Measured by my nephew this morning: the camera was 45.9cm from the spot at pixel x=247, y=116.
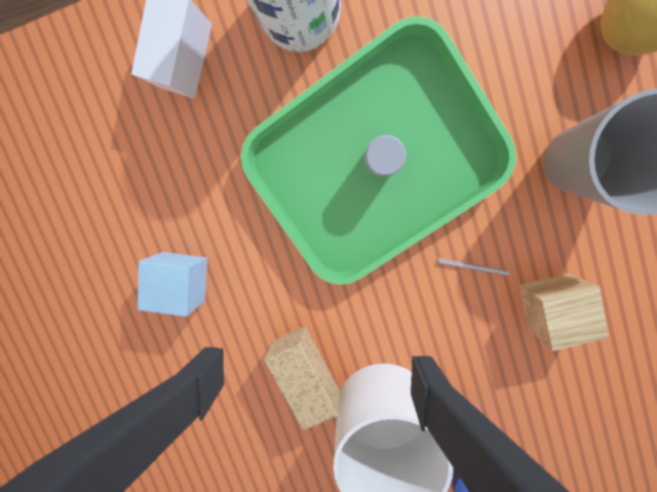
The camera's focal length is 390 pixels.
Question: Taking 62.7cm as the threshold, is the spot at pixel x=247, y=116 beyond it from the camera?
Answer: No

